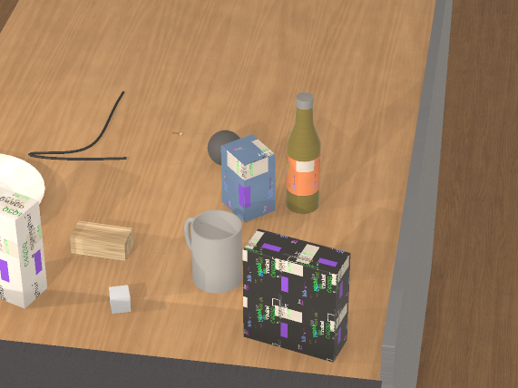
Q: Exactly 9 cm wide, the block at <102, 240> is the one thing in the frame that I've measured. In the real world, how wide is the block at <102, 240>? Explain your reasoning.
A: True span ≈ 9.0 cm (given)
No estimate is needed, so the answer is 9.0 cm.
